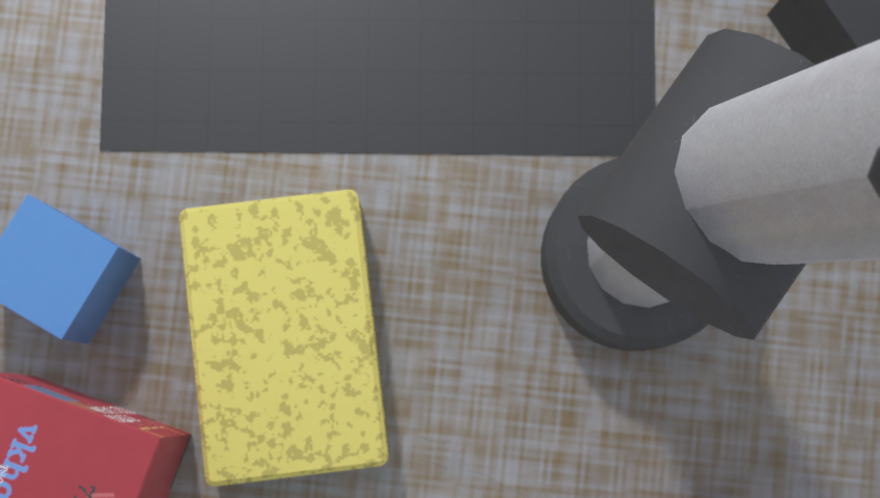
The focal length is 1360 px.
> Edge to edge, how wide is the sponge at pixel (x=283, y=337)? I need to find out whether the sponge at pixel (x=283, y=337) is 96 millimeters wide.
Approximately 75 millimeters
